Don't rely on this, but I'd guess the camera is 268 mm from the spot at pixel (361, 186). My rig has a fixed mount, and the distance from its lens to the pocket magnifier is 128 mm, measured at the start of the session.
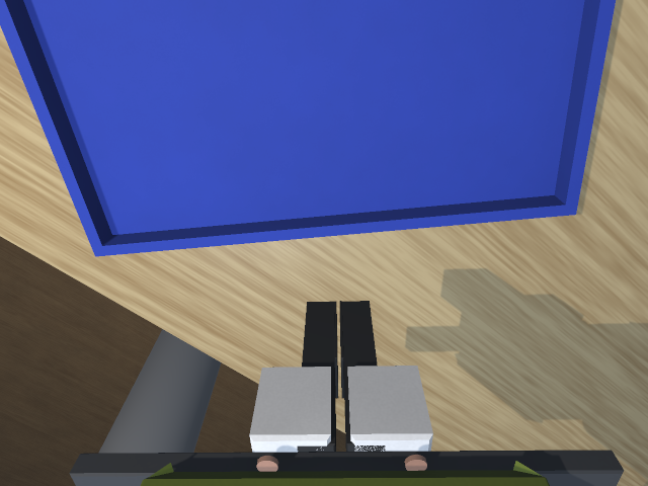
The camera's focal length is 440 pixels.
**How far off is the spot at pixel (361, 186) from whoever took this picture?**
261 mm

